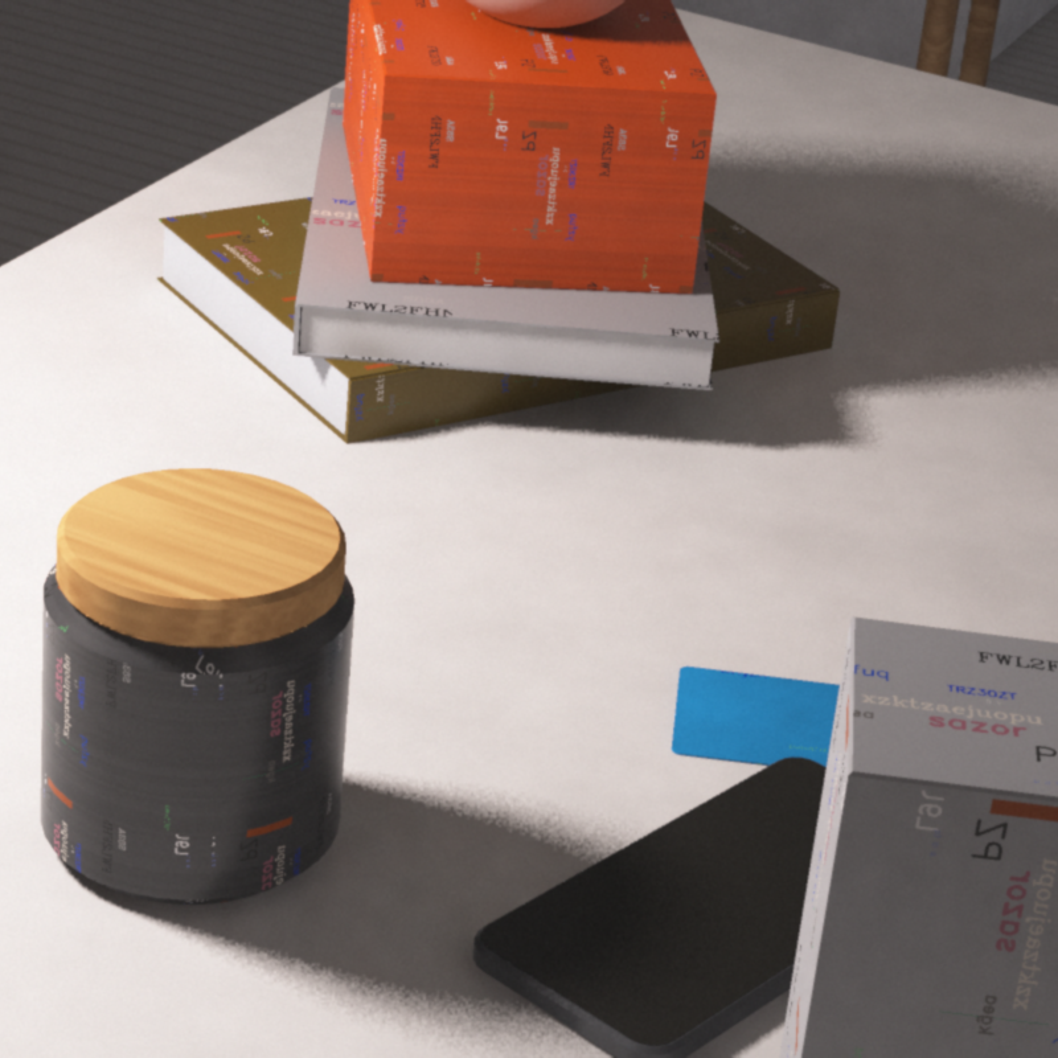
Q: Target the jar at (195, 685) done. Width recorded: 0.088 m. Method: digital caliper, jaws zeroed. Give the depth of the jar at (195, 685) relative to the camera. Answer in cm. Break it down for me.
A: Physical size = 8.8 cm (your figure)
Endpoints: (43, 684), (348, 688)
Size in pixels = √((348 - 43)² + (688 - 684)²) = 305 px
Focal length ≈ 2910 px
Depth = focal length × physical size / size in pixels = 2910 × 8.8 / 305 = 84.0 cm
